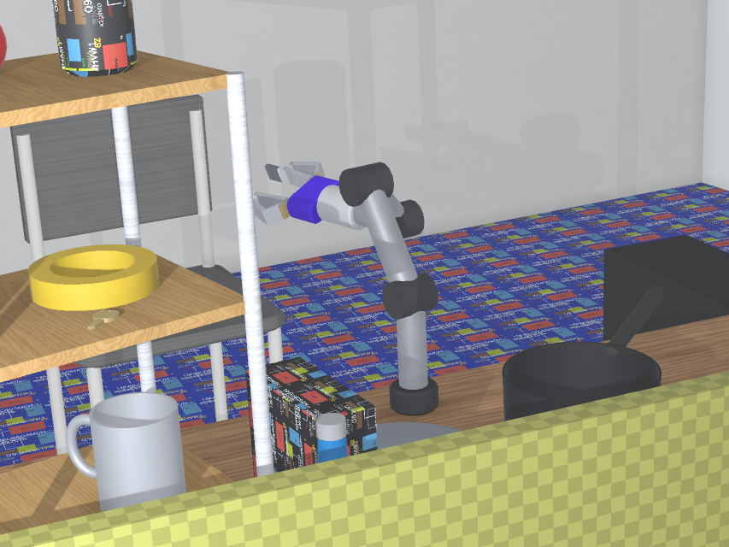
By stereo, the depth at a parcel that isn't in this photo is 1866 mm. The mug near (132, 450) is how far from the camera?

Roughly 1228 mm from the viewpoint.

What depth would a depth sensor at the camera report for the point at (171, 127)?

Around 3047 mm.

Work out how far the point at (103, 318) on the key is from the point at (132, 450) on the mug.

My estimate is 132 mm.

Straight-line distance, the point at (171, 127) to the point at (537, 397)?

It comes to 1558 mm.

